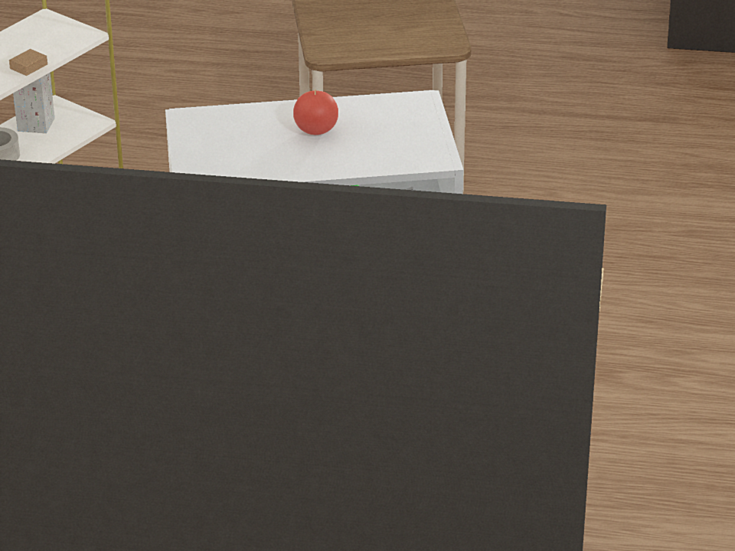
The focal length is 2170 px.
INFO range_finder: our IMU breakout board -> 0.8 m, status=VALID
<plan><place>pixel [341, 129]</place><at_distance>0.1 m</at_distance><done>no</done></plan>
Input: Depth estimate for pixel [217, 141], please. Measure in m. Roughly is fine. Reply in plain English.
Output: Its depth is about 3.9 m.
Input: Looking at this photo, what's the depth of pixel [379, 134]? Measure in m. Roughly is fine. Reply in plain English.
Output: About 4 m.
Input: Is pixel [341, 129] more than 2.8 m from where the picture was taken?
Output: yes
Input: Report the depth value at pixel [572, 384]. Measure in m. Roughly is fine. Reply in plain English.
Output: 3.7 m or so.
